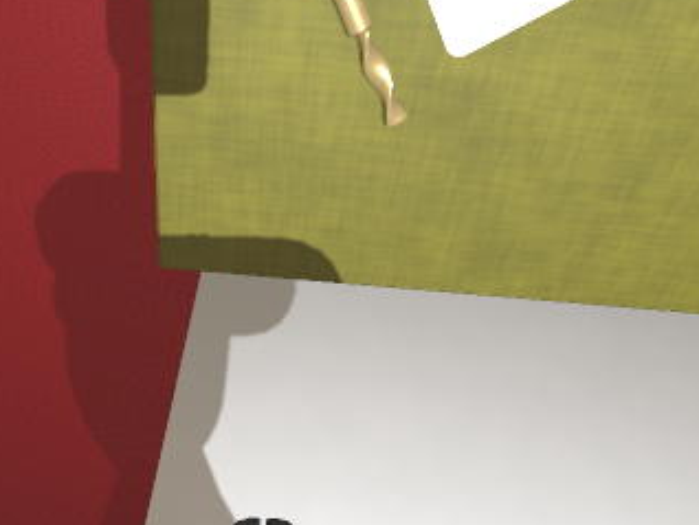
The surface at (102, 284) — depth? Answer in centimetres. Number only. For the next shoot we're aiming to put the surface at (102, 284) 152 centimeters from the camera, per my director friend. 120
